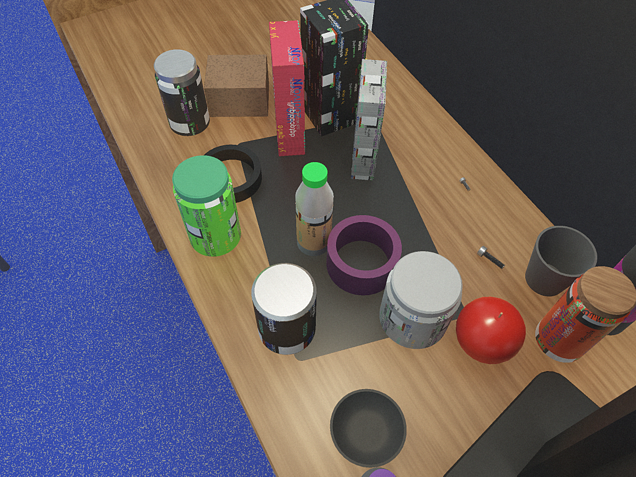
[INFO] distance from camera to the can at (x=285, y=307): 61 cm.
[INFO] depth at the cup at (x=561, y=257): 75 cm.
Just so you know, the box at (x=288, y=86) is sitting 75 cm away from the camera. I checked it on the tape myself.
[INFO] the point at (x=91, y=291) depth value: 166 cm.
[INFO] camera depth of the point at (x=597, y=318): 59 cm.
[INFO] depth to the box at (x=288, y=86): 75 cm.
